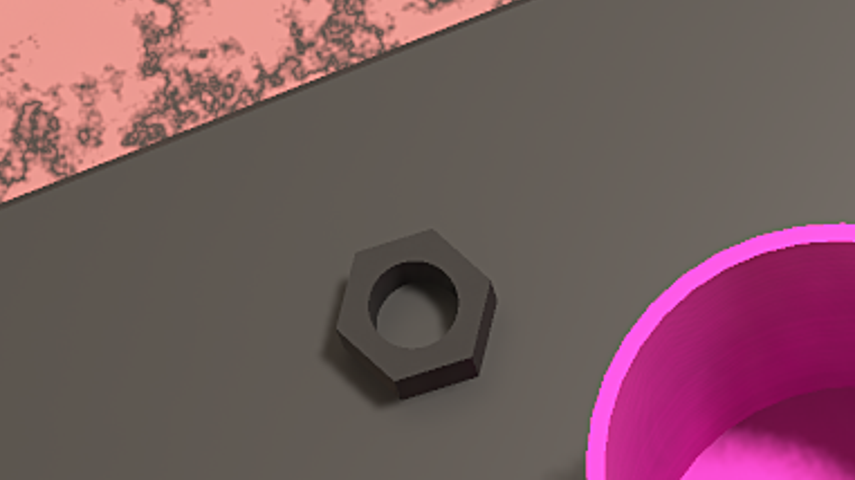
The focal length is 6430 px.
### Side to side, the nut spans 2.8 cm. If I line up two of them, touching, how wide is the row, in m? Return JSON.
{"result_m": 0.056}

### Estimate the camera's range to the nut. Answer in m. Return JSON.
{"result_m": 1.137}

